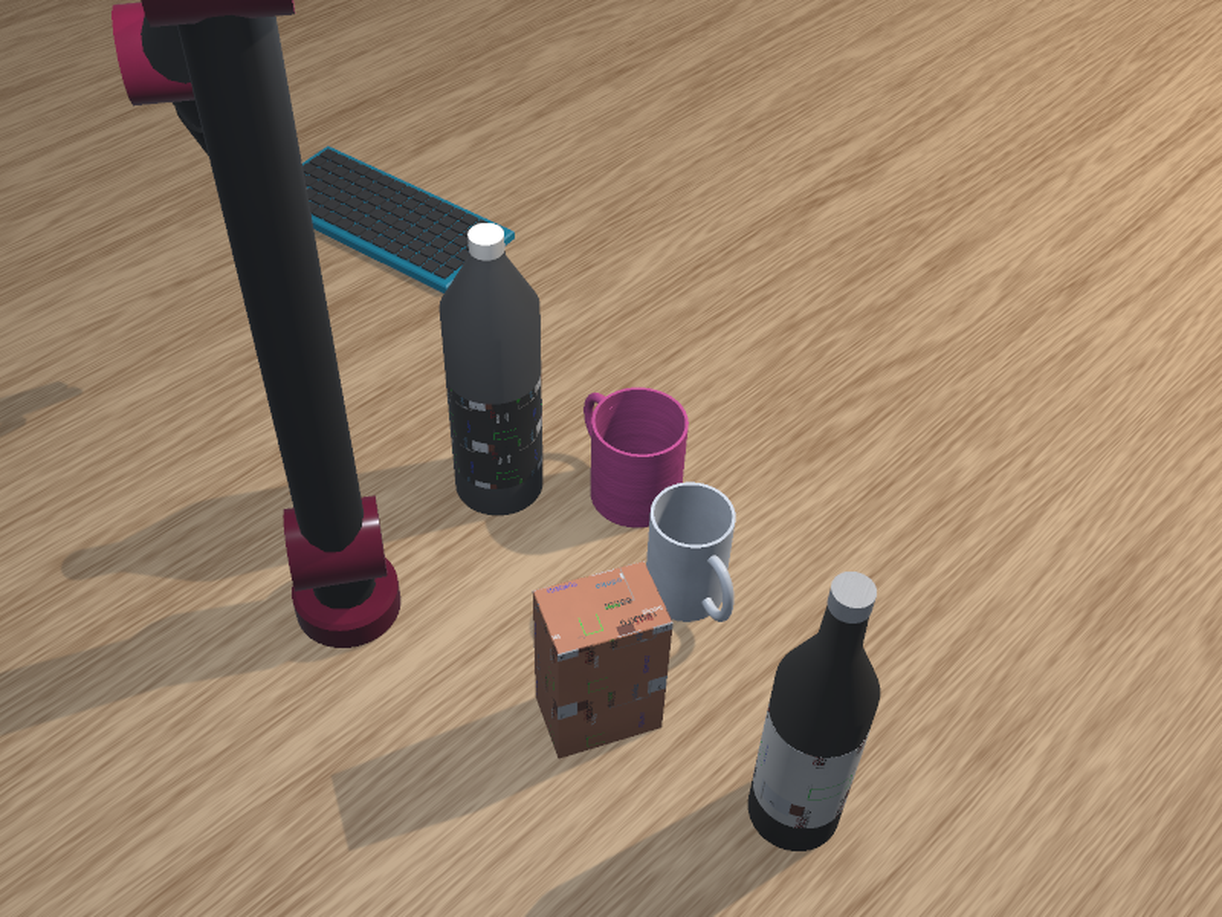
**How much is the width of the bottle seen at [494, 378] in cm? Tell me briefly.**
roughly 8.4cm

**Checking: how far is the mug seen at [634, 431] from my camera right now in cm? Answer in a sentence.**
It's about 129.4cm away.

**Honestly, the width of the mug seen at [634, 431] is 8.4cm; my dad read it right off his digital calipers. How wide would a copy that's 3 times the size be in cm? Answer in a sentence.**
That would be 25.2cm.

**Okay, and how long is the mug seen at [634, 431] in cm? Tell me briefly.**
12.7cm end to end.

